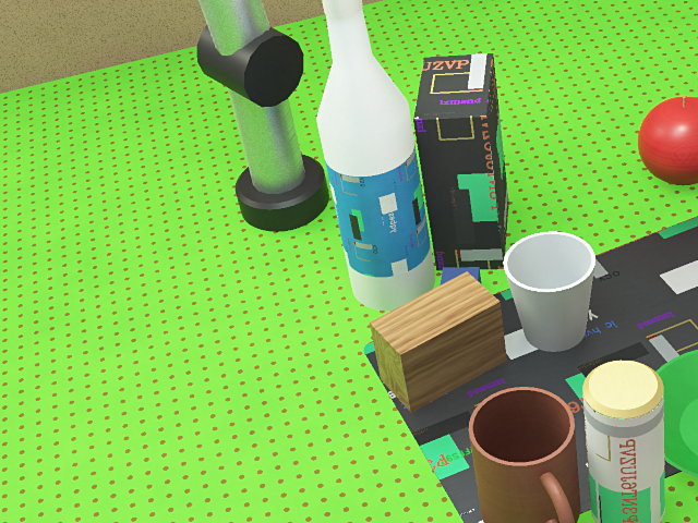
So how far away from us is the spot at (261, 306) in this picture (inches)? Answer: Around 48 inches.
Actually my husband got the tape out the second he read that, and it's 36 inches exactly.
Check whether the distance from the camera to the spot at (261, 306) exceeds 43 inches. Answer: No.
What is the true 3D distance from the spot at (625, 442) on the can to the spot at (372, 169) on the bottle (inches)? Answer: Straight line: 9 inches.
